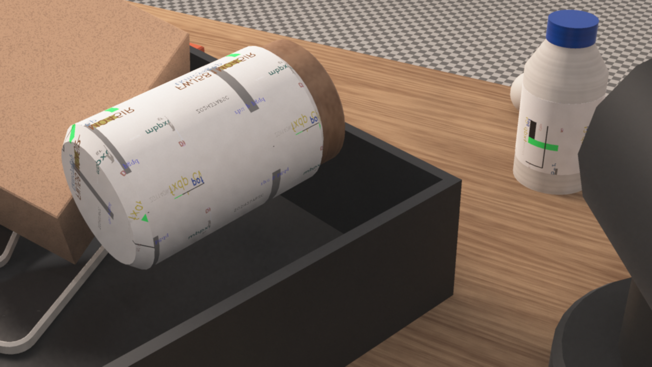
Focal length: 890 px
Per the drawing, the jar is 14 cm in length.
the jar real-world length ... 14 cm
